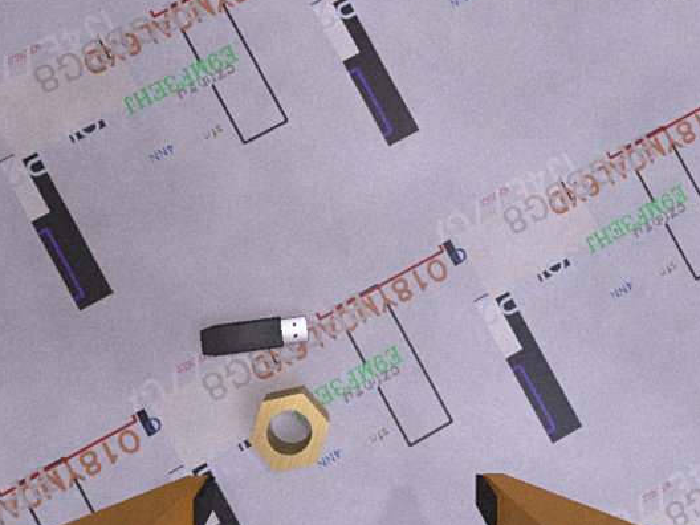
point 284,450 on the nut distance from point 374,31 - 21 cm
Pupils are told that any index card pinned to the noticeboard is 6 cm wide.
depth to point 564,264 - 24 cm
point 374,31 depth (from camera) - 24 cm
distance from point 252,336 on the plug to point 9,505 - 14 cm
